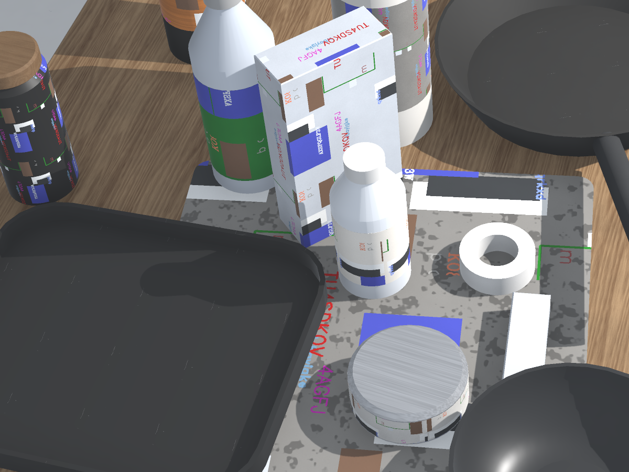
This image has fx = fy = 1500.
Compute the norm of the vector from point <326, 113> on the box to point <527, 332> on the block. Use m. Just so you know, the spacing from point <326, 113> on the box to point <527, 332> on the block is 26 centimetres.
0.26 metres.
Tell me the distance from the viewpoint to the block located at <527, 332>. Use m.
1.297 metres.
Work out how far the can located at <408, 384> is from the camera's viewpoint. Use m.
1.251 metres.
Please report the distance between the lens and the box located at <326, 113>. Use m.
1.318 metres.
